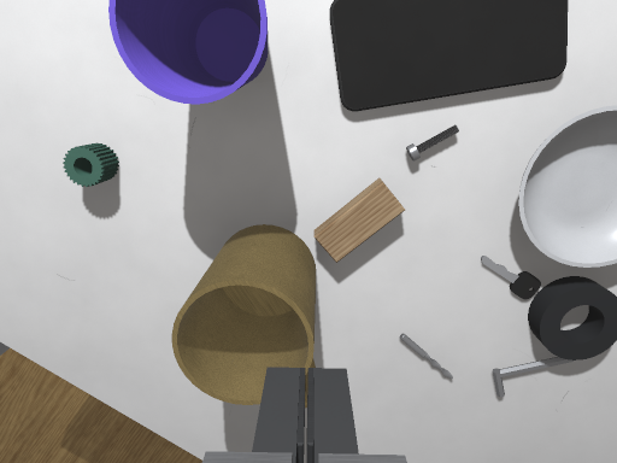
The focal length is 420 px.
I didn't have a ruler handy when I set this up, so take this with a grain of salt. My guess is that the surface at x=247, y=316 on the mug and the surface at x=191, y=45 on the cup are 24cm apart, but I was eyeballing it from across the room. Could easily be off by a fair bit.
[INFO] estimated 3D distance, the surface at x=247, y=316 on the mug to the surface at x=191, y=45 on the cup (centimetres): 19.8
